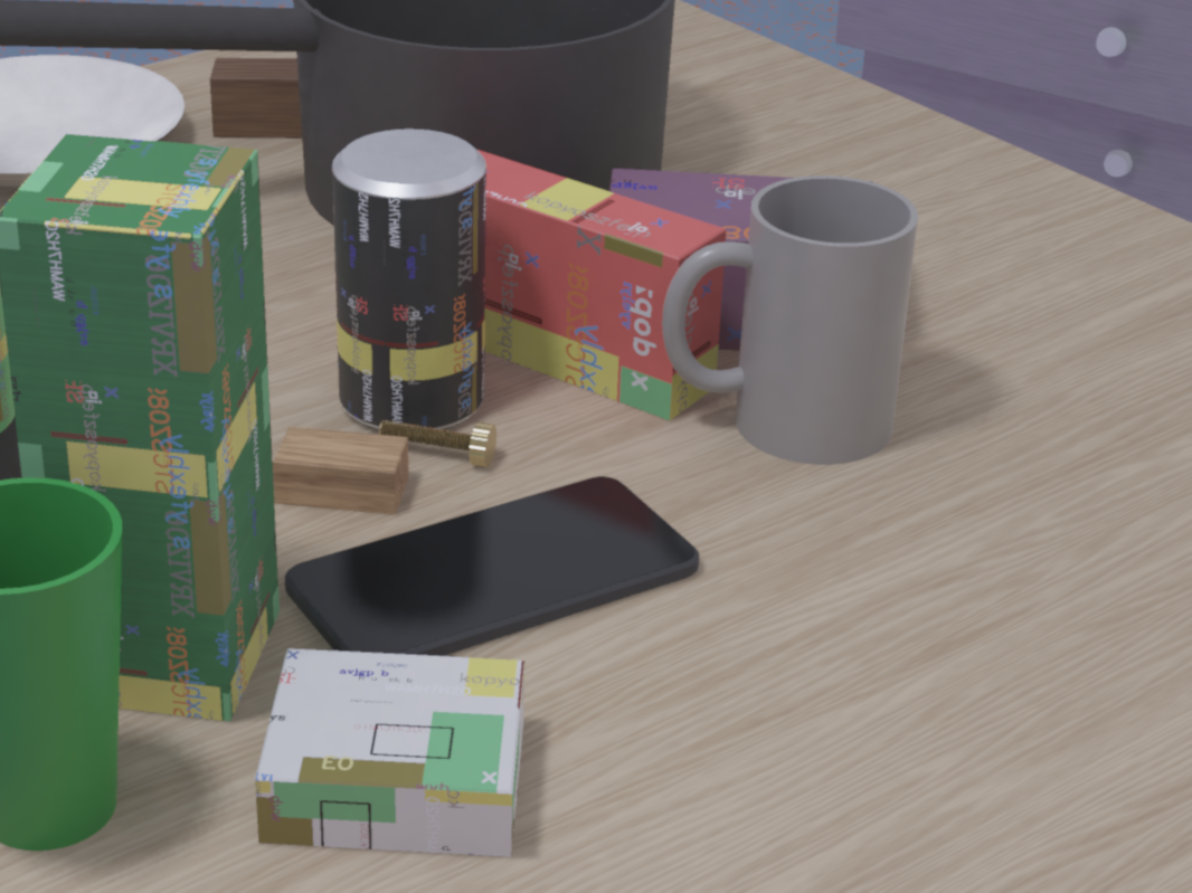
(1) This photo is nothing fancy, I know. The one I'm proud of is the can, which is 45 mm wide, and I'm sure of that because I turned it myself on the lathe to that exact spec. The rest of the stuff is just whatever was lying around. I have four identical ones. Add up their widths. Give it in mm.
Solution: 180 mm.
